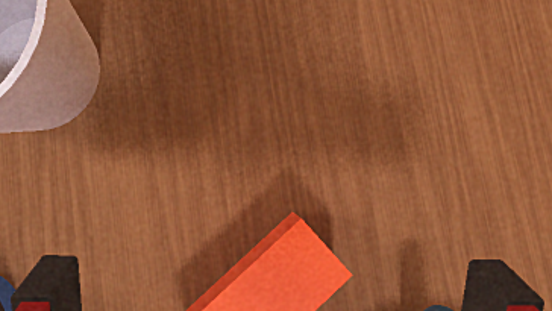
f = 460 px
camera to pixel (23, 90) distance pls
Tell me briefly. About 146 millimetres.
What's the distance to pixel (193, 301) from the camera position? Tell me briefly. Somewhere near 220 millimetres.
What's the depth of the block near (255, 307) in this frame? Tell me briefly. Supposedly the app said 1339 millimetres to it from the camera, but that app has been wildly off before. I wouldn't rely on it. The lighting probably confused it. Roughly 177 millimetres from the viewpoint.
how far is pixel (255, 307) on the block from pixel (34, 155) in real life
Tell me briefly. About 133 millimetres apart.
